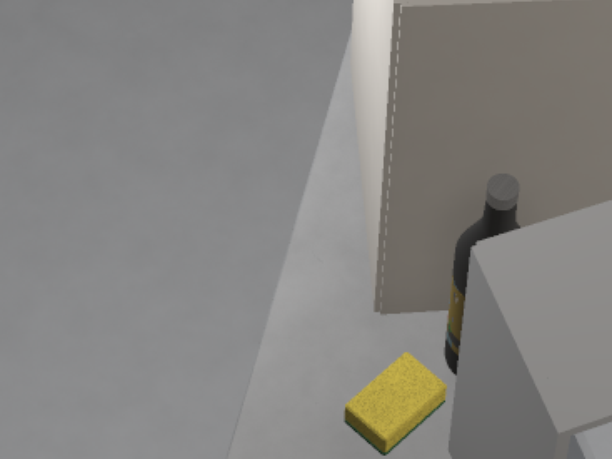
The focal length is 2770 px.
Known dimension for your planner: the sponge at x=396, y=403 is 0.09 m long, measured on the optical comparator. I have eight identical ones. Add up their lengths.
0.72 m
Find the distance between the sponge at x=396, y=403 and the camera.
2.63 m
